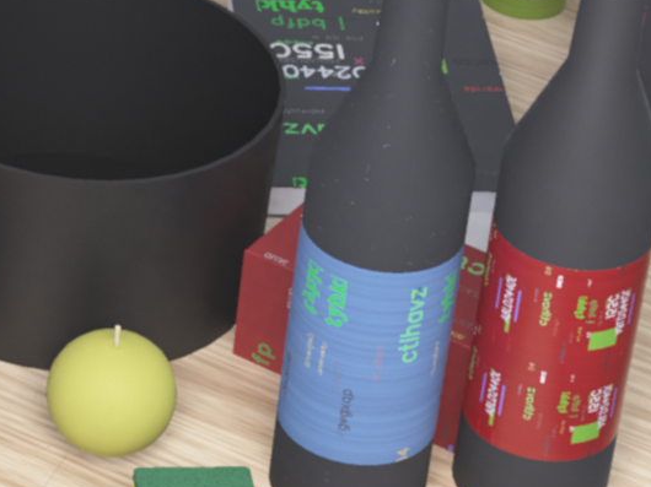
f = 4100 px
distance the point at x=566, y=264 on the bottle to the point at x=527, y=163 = 0.05 m
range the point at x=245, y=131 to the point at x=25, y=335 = 0.18 m
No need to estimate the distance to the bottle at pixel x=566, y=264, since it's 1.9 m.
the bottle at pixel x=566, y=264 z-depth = 1.9 m
